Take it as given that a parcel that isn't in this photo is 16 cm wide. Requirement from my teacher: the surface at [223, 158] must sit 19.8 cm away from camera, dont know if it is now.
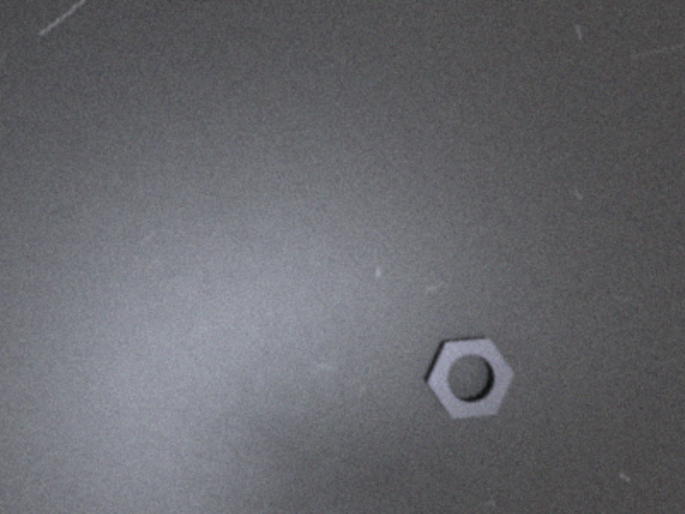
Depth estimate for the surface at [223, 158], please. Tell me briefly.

Roughly 23.3 cm from the viewpoint.

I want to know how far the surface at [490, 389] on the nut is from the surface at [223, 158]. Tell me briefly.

I'd say 9.1 cm.

